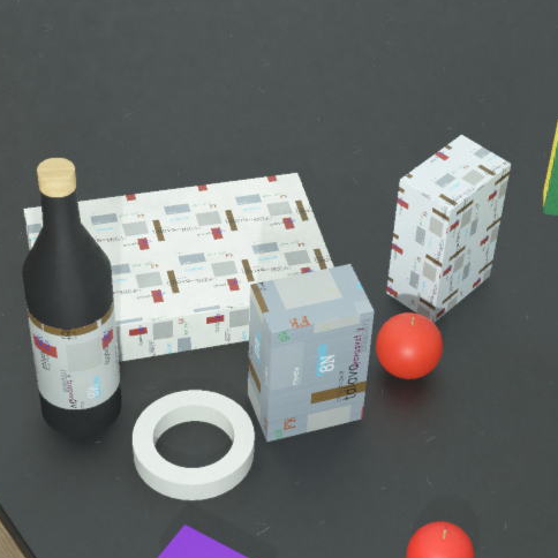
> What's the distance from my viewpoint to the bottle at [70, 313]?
approximately 1.24 meters
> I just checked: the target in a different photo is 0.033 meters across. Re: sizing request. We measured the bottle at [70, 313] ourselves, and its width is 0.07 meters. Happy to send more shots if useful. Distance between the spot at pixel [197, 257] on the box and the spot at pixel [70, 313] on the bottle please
approximately 0.23 meters
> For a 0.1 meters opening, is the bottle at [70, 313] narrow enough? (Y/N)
Y
